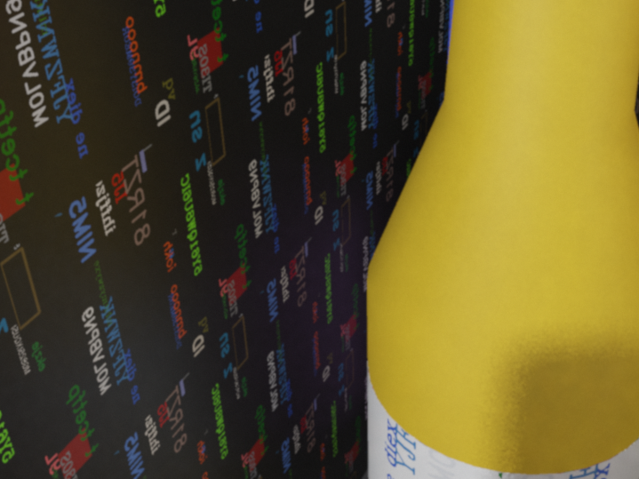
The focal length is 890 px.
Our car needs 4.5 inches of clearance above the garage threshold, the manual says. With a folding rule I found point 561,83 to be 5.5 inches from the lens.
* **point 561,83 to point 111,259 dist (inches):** 3.1
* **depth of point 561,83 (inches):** 5.5
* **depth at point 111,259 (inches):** 6
